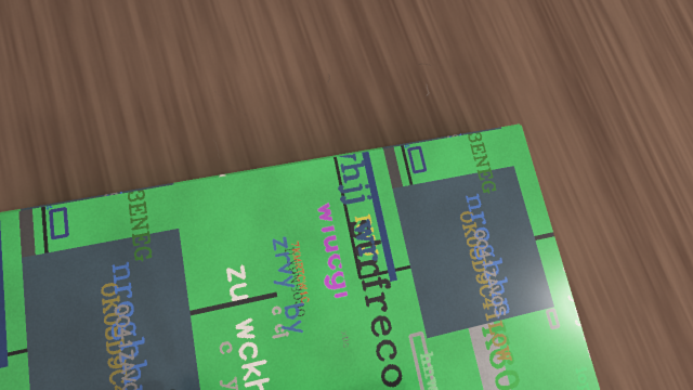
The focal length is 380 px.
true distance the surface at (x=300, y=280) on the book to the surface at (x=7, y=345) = 10 cm
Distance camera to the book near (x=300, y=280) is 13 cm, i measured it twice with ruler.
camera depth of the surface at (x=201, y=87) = 16 cm
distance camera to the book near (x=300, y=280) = 13 cm
